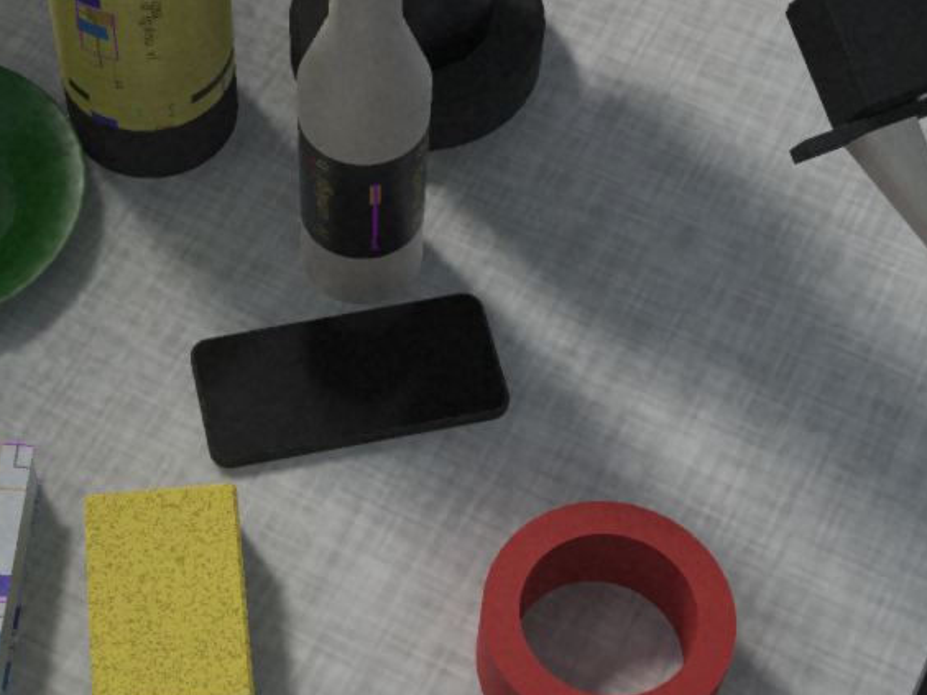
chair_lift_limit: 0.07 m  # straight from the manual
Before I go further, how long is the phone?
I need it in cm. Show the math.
Distance from the camera ≈ 102.7 cm
Endpoints: (200, 407), (494, 352)
Span in the image = √((494 - 200)² + (407 - 352)²) = 299 px
Focal length ≈ 2160 px
True span = distance from the camera · span in the image / focal length = 102.7 · 299 / 2160 = 14.2 cm
